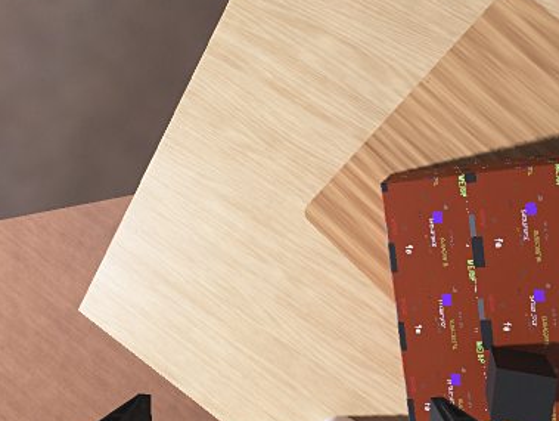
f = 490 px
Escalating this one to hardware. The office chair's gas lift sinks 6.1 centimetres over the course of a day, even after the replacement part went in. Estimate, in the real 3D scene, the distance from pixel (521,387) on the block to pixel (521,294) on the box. Approximately 5.7 centimetres.
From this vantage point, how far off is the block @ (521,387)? Approximately 29.1 centimetres.
